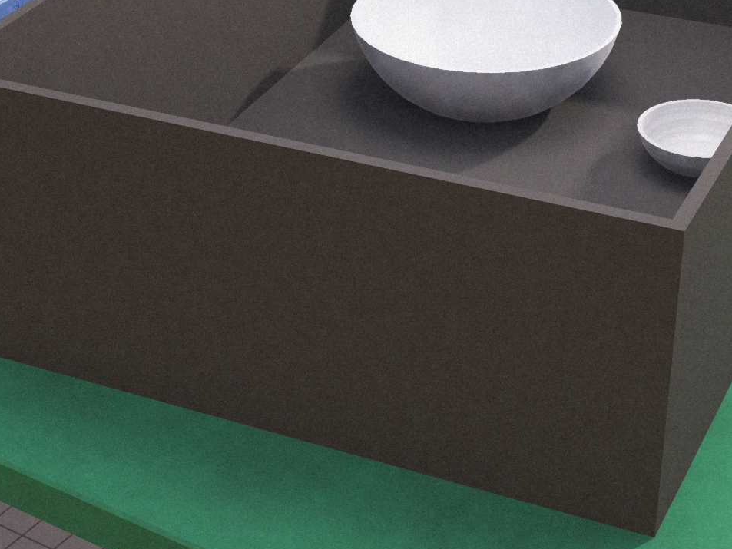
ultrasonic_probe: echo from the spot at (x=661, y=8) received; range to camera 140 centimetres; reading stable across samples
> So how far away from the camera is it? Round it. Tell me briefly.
140 centimetres from the camera.
